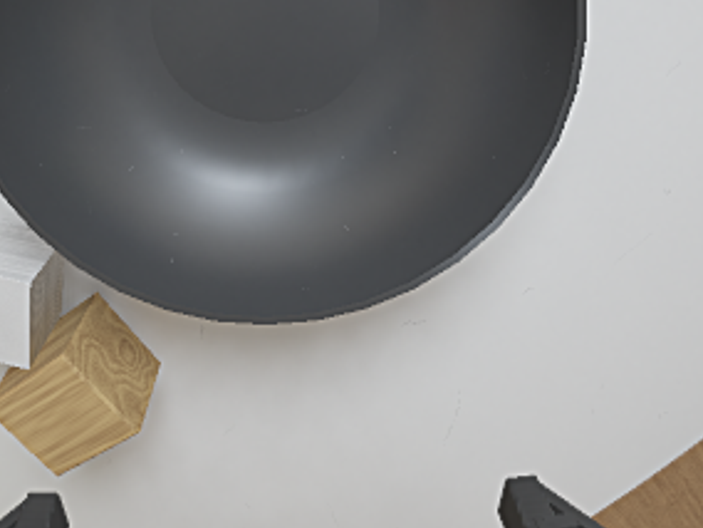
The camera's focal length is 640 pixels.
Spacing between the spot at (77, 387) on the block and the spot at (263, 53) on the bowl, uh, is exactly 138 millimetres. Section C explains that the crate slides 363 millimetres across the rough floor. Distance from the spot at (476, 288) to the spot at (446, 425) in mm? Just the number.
74
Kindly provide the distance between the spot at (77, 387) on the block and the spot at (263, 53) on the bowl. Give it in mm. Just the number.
138
